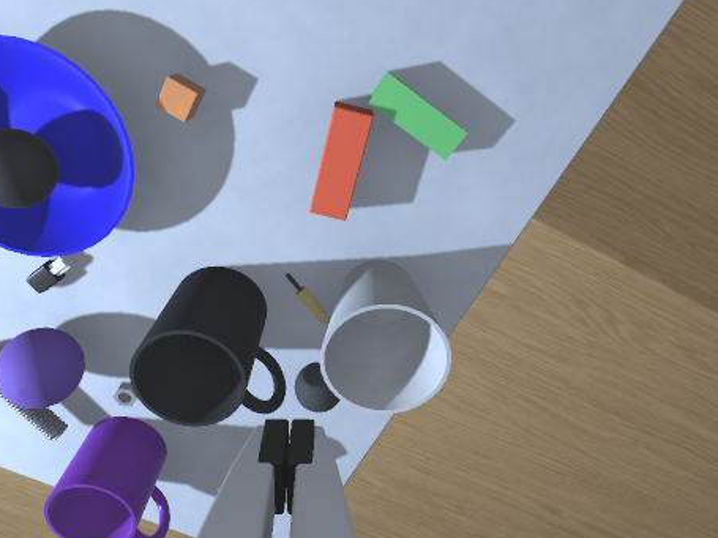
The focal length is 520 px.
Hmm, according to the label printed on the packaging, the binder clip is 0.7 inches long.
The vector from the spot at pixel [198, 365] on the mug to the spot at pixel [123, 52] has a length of 9.8 inches.
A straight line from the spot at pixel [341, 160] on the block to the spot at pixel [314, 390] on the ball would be 7.6 inches long.
